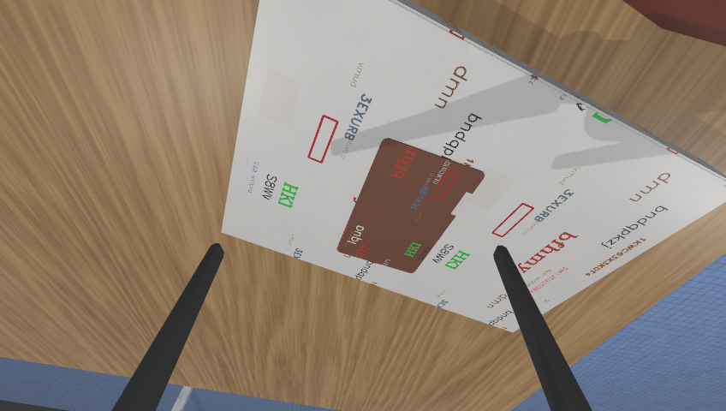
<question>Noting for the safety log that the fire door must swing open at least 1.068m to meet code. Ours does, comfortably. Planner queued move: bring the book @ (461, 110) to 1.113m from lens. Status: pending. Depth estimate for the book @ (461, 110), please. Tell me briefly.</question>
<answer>Somewhere near 0.13m.</answer>
